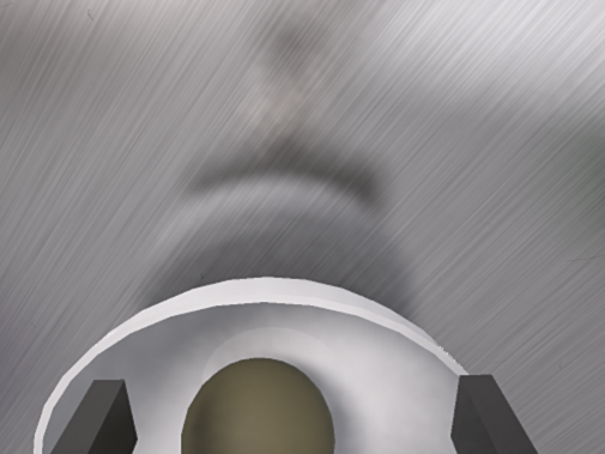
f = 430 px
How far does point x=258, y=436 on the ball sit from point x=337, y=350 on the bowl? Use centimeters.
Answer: 6.6 cm
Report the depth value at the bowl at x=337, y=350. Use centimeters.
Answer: 21.5 cm
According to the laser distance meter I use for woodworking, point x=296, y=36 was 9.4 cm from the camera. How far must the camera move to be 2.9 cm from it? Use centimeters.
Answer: 6.5 cm
